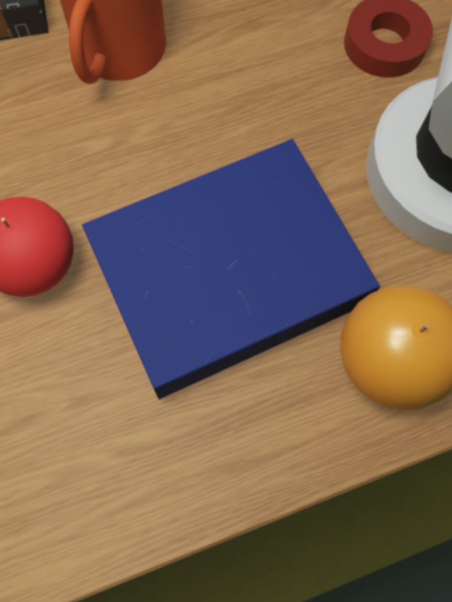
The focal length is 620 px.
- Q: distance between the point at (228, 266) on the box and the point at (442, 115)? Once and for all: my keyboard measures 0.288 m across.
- From the point at (228, 266) on the box to the point at (442, 115) it is 0.159 m.
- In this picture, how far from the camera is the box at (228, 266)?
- The distance between the lens and the box at (228, 266) is 0.417 m.
